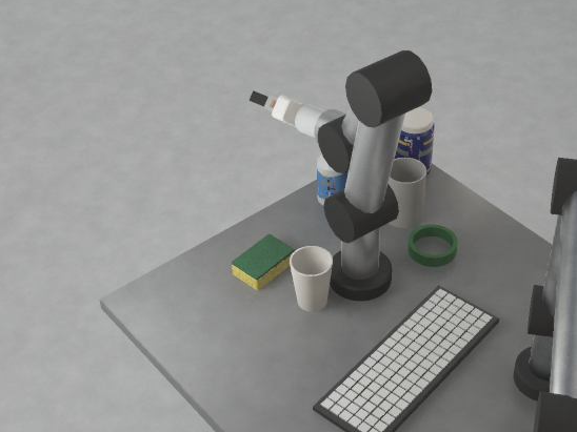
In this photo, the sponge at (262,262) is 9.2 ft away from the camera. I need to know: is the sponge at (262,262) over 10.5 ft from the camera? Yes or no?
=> No.
